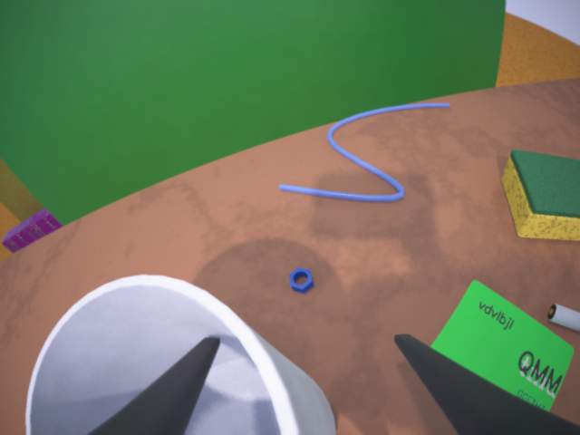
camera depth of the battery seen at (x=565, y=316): 0.098 metres
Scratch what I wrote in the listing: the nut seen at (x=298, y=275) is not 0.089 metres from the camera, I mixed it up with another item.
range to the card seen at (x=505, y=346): 0.11 metres
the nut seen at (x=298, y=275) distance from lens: 0.167 metres
